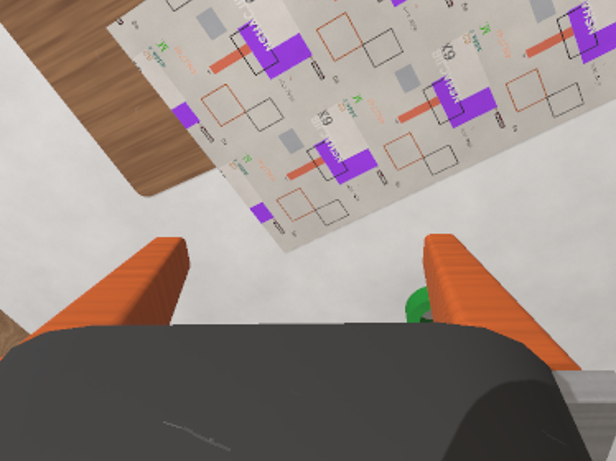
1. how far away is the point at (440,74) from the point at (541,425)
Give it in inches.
13.1
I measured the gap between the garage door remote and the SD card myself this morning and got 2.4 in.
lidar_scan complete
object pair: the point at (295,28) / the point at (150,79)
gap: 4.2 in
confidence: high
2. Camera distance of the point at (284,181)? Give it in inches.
16
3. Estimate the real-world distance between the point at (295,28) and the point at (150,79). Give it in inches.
4.2
